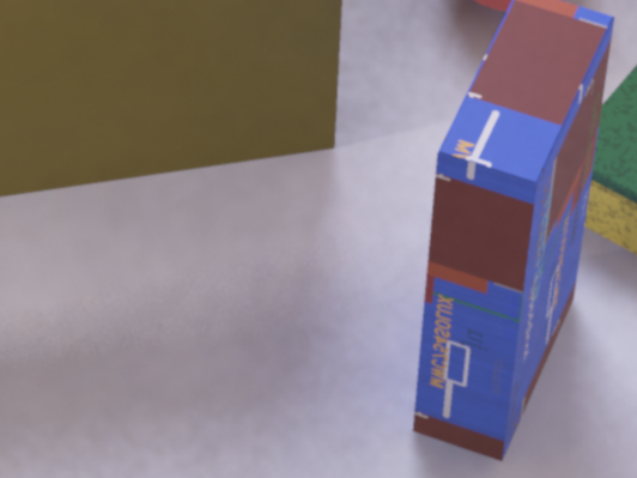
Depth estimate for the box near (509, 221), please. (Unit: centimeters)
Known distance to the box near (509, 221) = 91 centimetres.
91 centimetres.
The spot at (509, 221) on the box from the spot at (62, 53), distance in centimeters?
About 17 centimetres.
